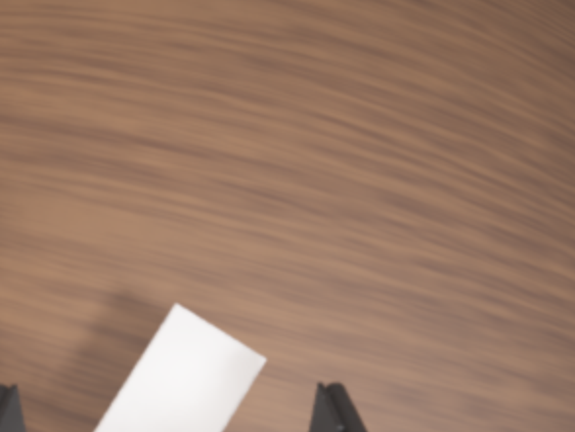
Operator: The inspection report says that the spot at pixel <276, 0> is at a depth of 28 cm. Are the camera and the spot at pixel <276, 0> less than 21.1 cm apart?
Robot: nope
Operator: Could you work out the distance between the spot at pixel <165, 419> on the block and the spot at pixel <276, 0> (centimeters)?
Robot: ~23.6 cm
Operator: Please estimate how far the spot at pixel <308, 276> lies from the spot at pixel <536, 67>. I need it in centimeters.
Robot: ~22.3 cm
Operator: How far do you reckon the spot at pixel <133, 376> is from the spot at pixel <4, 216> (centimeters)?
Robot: ~11.7 cm
